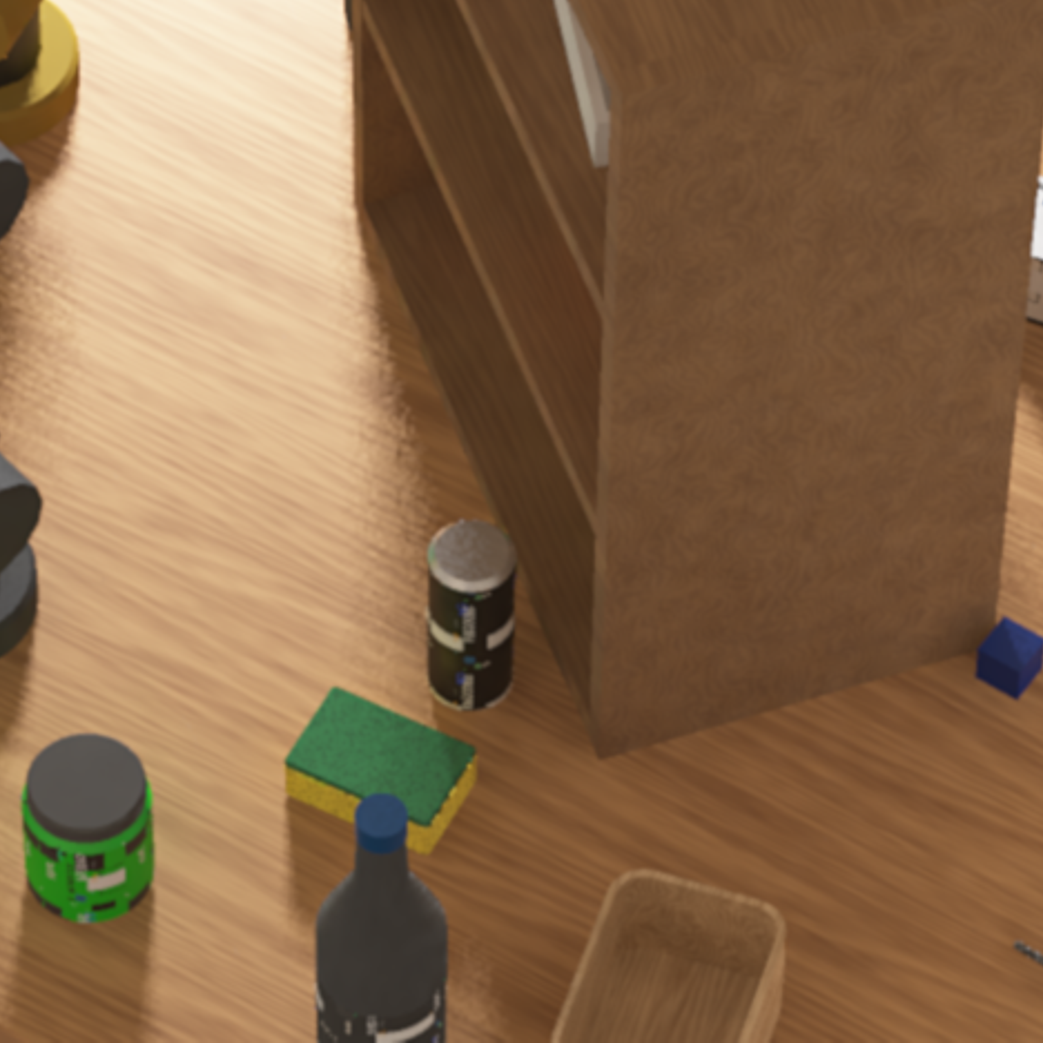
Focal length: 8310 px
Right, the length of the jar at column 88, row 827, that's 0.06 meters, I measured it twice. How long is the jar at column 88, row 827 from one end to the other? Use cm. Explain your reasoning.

Real size = 6.0 cm (given)
There's nothing to calculate: the length is 6.0 cm.
